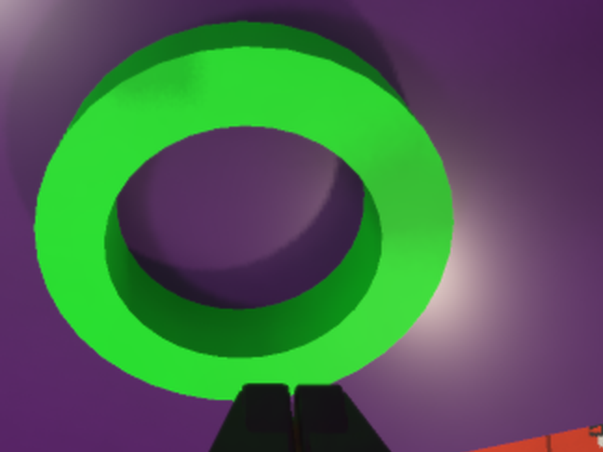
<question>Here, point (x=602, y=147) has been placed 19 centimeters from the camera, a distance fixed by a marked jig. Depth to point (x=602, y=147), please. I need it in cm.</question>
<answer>19</answer>
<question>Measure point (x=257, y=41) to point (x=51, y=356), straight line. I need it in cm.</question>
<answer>13.5</answer>
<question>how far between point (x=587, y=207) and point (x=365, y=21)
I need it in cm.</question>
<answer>9.1</answer>
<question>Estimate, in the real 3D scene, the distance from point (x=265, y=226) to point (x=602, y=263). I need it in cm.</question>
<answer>10.9</answer>
